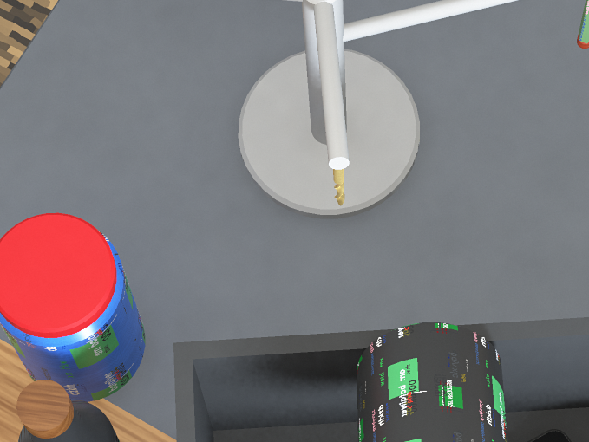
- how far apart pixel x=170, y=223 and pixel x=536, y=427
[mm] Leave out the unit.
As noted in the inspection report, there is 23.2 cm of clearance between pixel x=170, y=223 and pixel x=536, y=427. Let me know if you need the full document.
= 232
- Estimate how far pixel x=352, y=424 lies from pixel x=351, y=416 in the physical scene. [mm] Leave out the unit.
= 12
